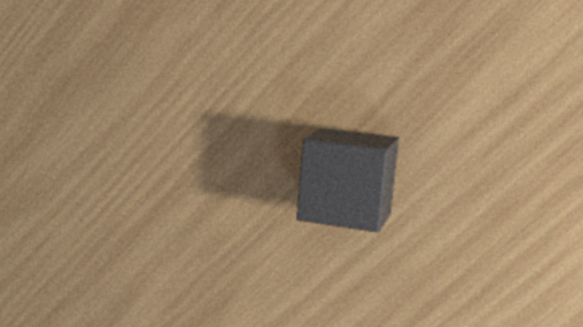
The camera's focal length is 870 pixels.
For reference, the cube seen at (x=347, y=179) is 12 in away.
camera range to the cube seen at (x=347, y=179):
12 in
